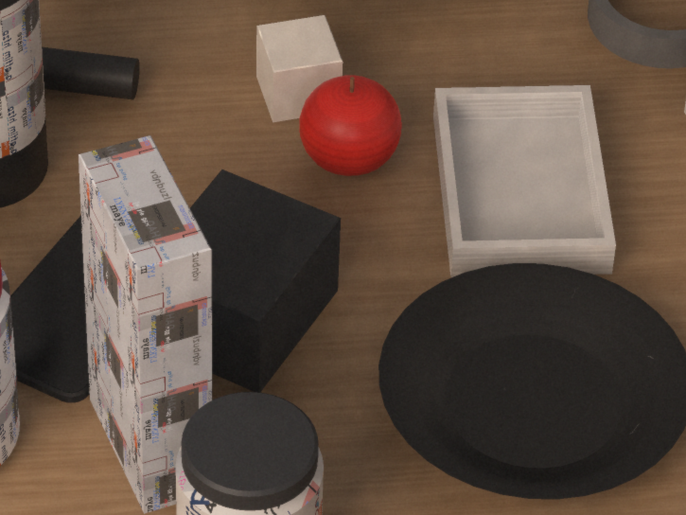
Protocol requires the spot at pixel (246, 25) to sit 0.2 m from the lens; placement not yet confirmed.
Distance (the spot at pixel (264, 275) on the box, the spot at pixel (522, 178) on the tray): 0.21 m
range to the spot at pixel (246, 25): 1.91 m
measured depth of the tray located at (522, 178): 1.82 m
